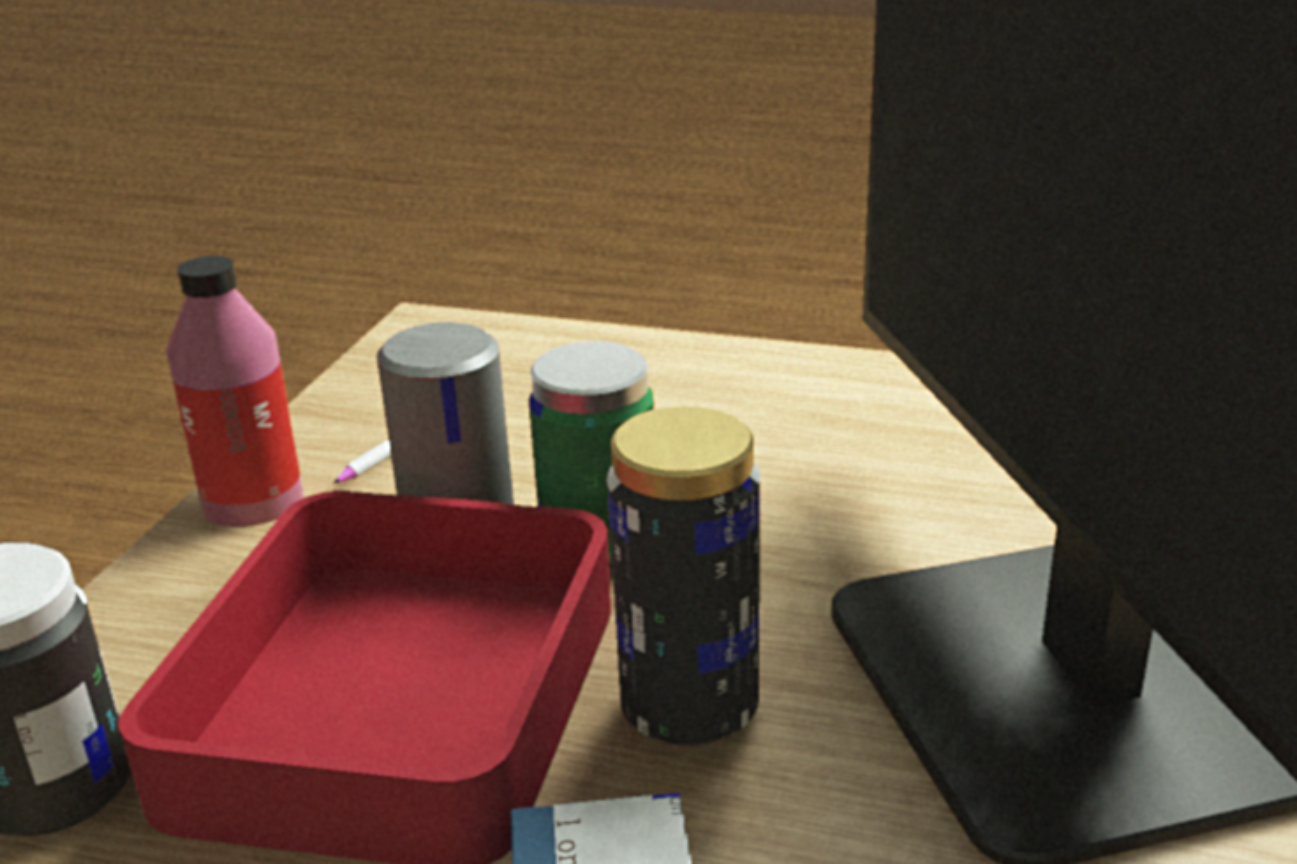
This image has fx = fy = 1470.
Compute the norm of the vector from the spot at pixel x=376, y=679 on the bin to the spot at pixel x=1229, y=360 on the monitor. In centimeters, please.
43 centimetres

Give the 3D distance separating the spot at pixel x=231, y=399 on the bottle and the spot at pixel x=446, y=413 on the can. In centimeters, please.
14 centimetres

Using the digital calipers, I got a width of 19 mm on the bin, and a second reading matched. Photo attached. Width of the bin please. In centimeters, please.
It looks closer to 19 centimetres, so I'd double-check that 19 mm.

